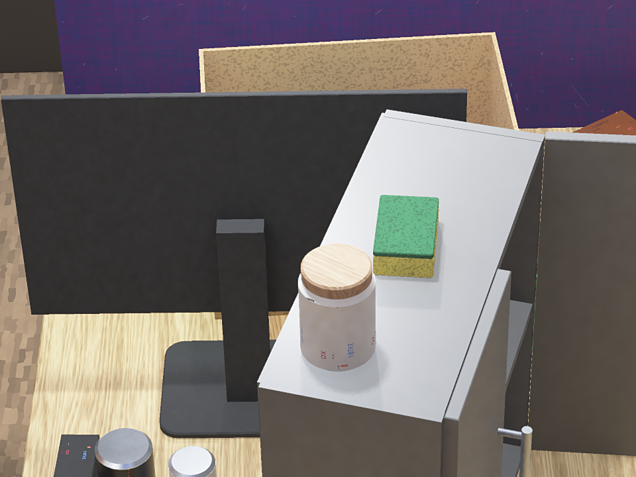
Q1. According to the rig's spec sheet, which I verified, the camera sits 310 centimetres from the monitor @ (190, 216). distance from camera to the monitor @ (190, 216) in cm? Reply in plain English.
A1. That's given as 310 centimetres.

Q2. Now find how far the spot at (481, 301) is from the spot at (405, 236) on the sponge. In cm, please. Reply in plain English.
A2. Straight line: 13 centimetres.

